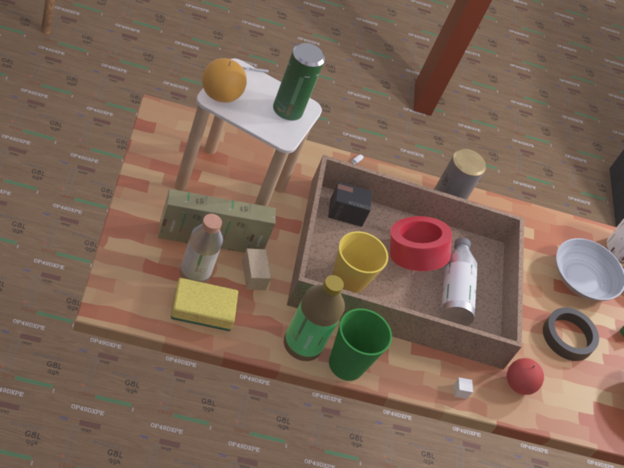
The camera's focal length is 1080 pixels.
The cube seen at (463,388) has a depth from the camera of 1.82 m.
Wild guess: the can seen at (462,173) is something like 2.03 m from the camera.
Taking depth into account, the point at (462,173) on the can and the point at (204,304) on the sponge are 0.56 m apart.
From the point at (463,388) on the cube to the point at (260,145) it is 0.61 m.
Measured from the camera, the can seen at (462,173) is 2.01 m away.
